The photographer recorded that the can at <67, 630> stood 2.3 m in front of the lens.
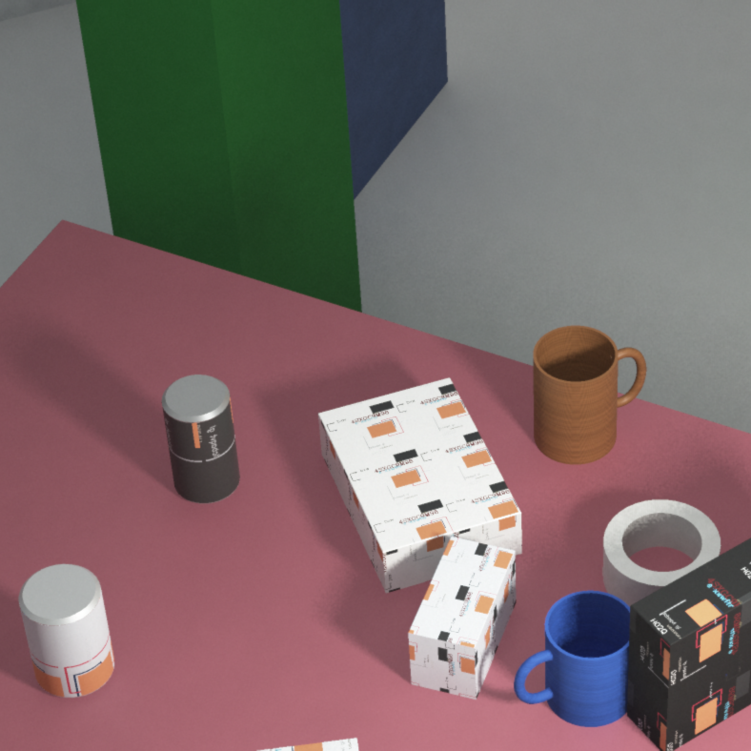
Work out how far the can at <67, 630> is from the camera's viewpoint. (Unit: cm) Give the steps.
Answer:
Distance from the camera = 230.0 cm (from the question)
Answer: 230.0 cm
